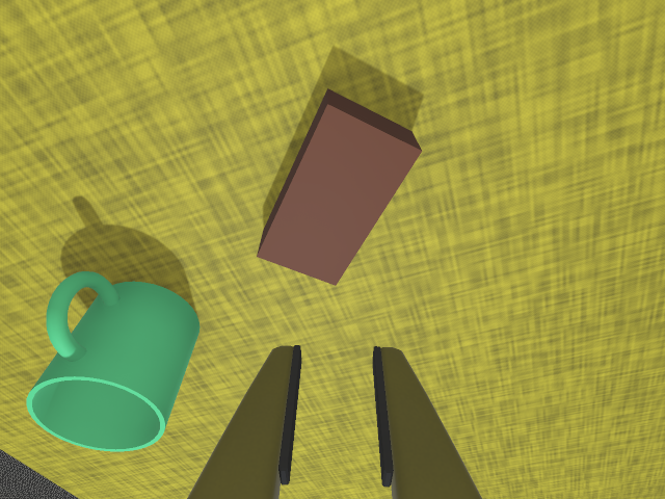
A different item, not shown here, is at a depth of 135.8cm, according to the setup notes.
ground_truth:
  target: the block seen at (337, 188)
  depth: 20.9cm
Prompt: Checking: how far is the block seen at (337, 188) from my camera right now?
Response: It's 20.9cm.

